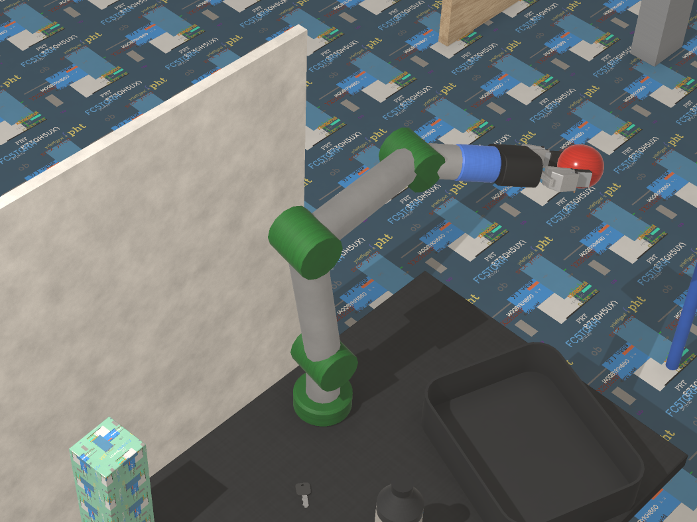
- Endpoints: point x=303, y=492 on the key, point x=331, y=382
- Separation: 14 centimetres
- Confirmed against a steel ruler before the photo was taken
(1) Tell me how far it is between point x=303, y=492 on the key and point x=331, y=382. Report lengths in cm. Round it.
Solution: 14
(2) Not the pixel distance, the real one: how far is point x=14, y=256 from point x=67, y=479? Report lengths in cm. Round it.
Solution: 49
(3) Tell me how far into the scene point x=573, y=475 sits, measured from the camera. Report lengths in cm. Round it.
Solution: 179
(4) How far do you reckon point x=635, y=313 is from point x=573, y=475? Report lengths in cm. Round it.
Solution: 105
